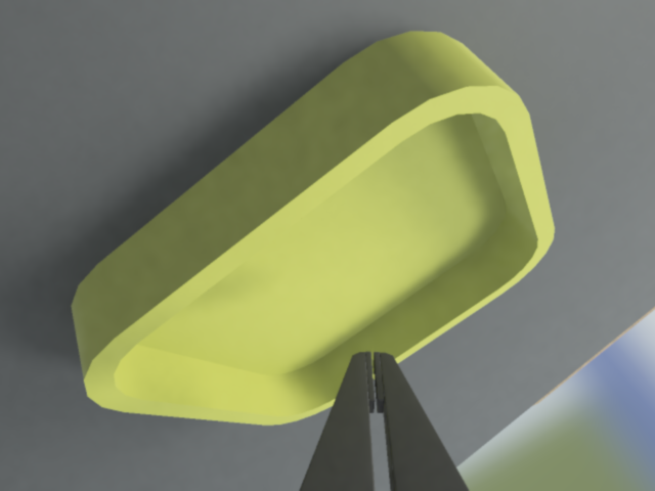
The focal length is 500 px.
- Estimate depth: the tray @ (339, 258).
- Around 14.8 cm.
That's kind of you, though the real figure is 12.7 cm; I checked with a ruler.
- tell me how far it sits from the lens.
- 12.7 cm.
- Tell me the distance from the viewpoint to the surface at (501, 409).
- Around 43.4 cm.
